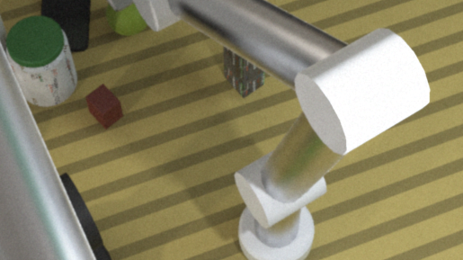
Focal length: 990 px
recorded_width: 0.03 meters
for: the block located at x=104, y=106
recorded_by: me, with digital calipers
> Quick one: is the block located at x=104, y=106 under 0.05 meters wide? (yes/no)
yes
